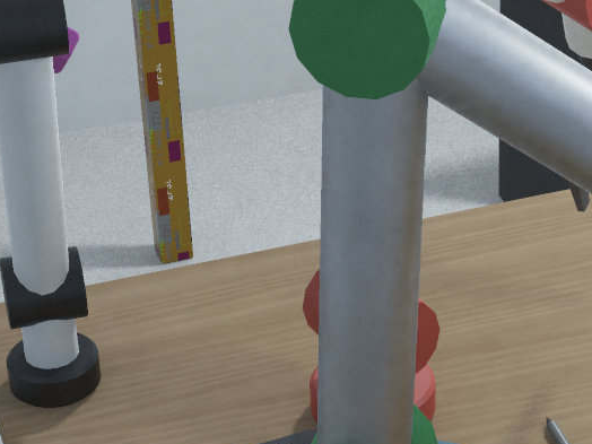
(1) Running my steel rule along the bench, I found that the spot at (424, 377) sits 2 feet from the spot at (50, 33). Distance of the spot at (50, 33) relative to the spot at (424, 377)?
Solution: The Euclidean distance from the spot at (424, 377) to the spot at (50, 33) measures 2 feet.
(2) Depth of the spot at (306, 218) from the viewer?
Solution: The z-distance from the camera to the spot at (306, 218) is 15.5 feet.
